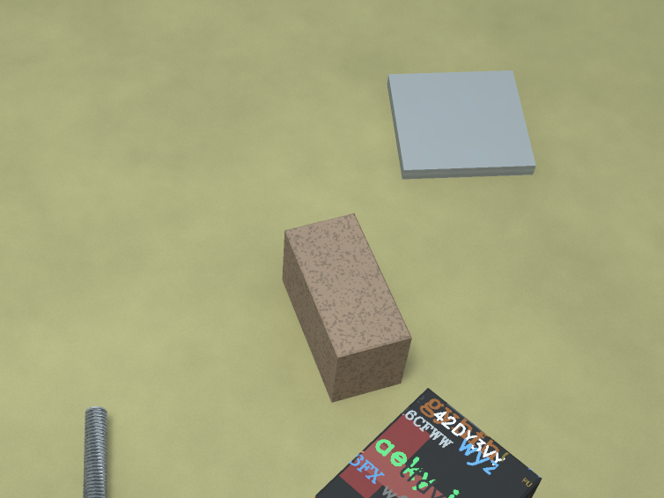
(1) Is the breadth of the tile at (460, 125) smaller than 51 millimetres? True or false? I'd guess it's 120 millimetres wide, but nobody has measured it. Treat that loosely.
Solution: False
